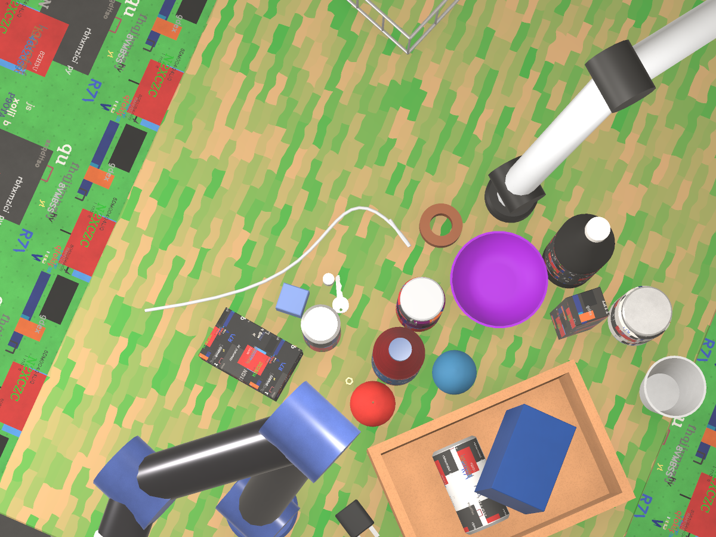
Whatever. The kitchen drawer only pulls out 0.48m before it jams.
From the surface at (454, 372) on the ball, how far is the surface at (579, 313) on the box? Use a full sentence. Measured point to point, the surface at (454, 372) on the ball and the surface at (579, 313) on the box are 0.21m apart.
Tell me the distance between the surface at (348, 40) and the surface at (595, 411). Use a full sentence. A straight line from the surface at (348, 40) to the surface at (595, 411) would be 0.64m long.
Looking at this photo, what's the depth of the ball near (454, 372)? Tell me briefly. The camera depth at the ball near (454, 372) is 2.44m.
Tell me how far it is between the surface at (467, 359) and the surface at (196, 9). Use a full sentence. Taking depth into account, the surface at (467, 359) and the surface at (196, 9) are 1.12m apart.
